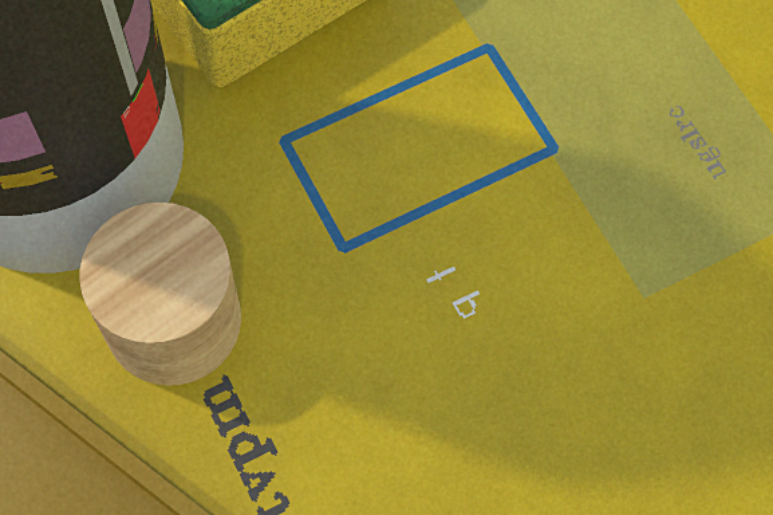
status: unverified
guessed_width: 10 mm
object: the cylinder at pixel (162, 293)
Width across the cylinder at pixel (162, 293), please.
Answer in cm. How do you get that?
Distance ≈ 33.0 cm
Edge pixels: (98, 326), (230, 260)
Span in the image = √((230 − 98)² + (326 − 260)²) = 148 px
Focal length ≈ 1310 px
Physical span = distance × span in the image / focal length = 33.0 × 148 / 1310 = 3.7 cm
